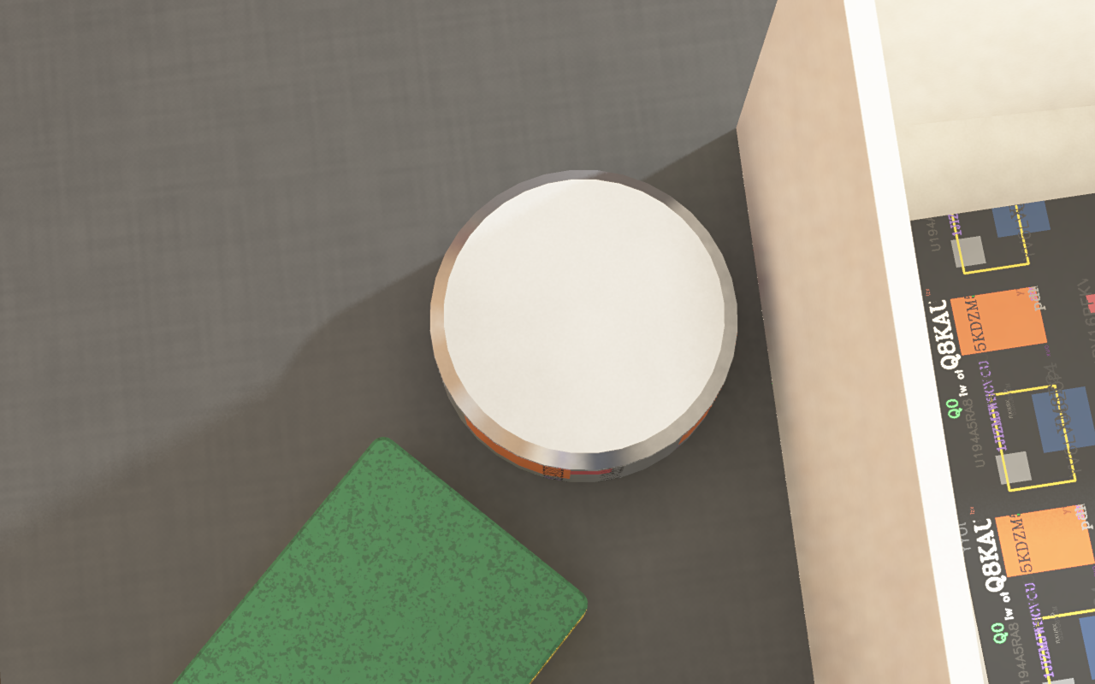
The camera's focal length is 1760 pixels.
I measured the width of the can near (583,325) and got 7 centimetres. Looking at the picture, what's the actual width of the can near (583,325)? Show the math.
Real size = 7.0 cm, as given
No estimate is needed, so the answer is 7.0 cm.
